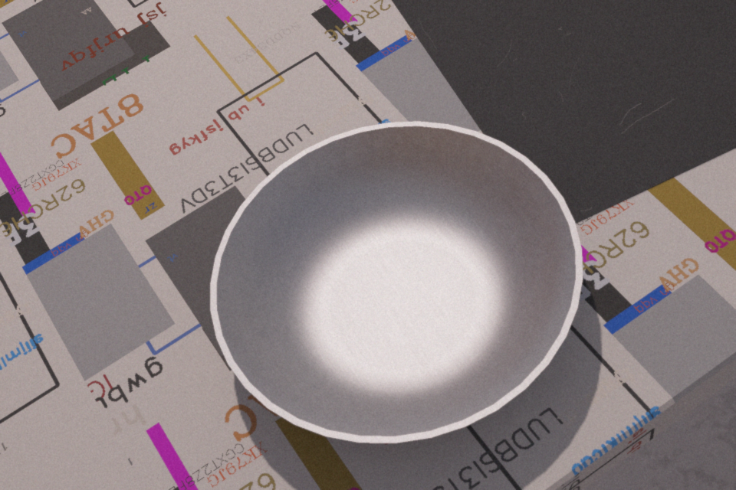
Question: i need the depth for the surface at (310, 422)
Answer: about 45.5 centimetres

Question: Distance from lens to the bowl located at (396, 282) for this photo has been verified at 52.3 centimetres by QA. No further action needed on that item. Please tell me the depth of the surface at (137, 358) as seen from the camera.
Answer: about 52.8 centimetres

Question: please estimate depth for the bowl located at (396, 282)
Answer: 52.3 centimetres

